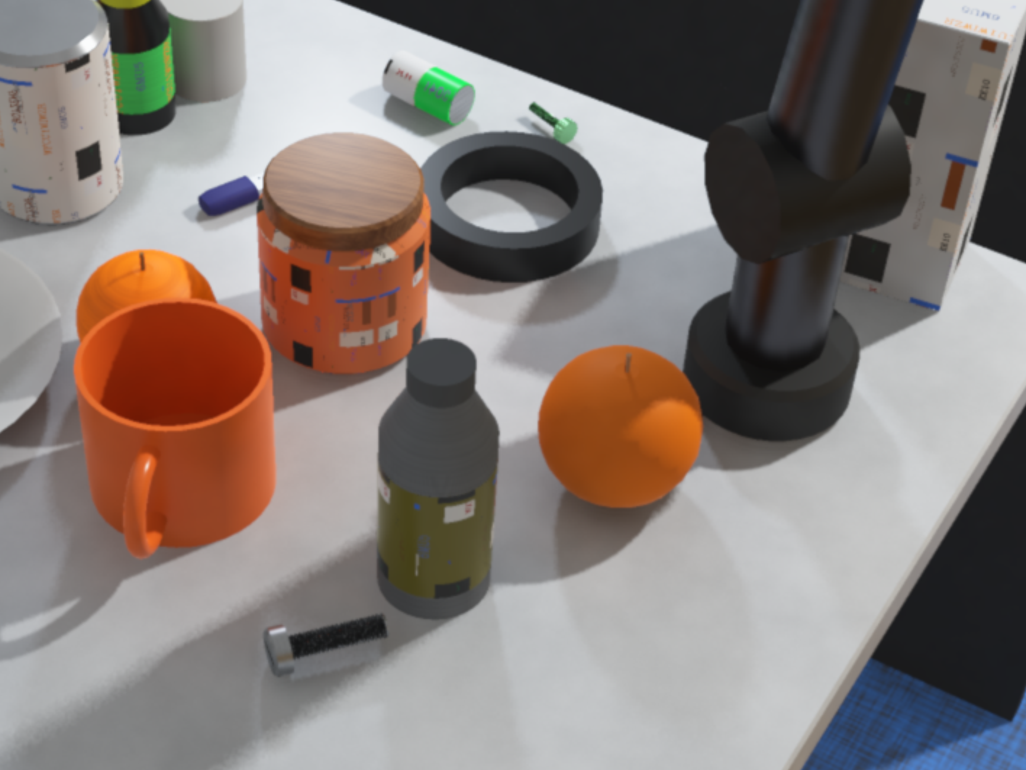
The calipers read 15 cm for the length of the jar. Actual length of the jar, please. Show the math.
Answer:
Actual span = 15.0 cm (given)
So the length is 15.0 cm.
